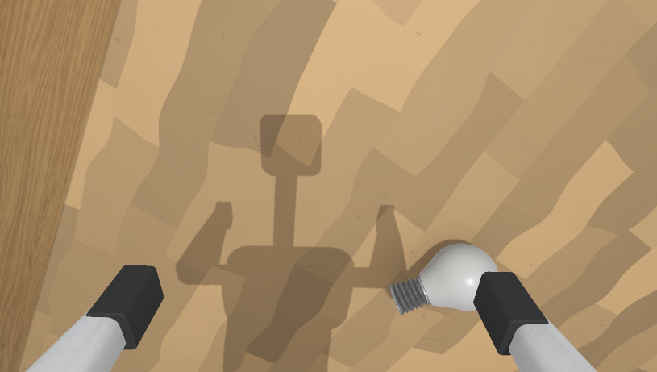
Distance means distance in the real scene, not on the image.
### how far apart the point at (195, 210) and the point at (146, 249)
Somewhere around 0.06m.

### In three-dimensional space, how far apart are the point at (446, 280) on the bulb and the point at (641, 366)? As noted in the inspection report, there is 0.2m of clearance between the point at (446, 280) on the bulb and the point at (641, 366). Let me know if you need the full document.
Using the given value, 0.2m.

